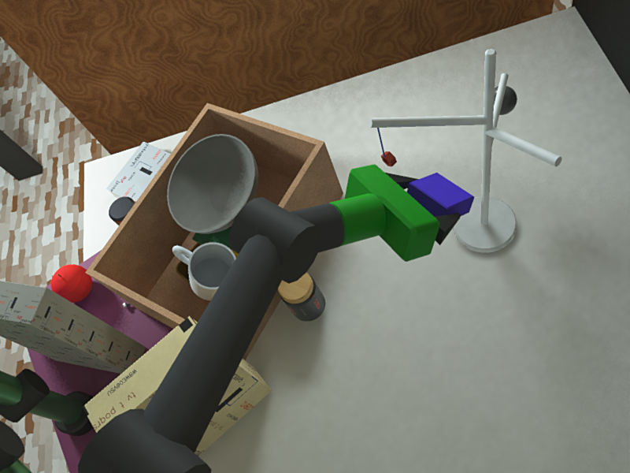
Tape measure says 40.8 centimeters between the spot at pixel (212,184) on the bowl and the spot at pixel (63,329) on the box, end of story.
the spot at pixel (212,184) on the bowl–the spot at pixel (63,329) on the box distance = 40.8 centimeters
